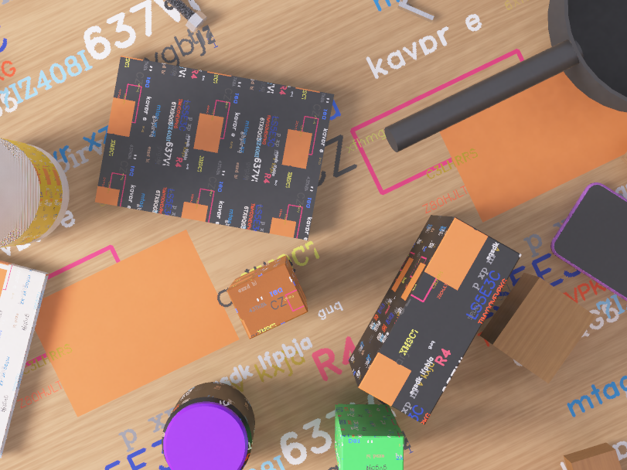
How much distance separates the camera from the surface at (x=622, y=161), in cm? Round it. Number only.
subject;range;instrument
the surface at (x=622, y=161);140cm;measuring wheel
140
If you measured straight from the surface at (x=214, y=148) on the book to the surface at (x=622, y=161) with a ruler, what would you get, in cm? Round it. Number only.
37
